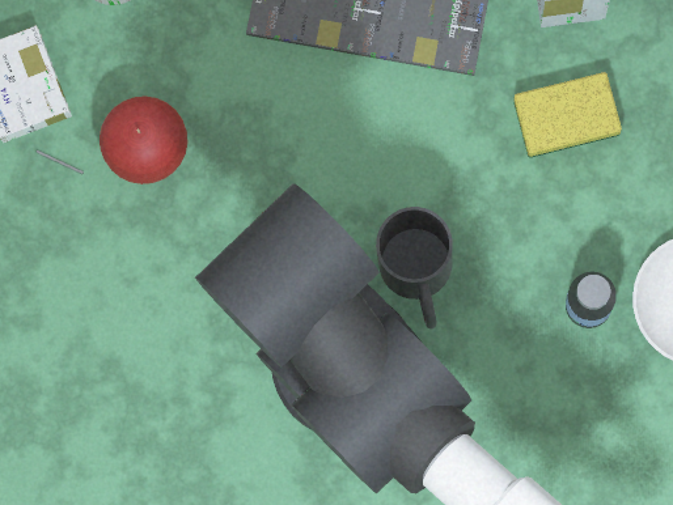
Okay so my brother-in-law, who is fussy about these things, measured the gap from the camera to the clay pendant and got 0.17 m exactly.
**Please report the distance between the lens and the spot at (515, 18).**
2.73 m

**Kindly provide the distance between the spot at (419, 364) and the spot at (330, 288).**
0.1 m

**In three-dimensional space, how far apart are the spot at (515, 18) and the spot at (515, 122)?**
0.1 m

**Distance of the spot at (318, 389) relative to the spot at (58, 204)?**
0.45 m

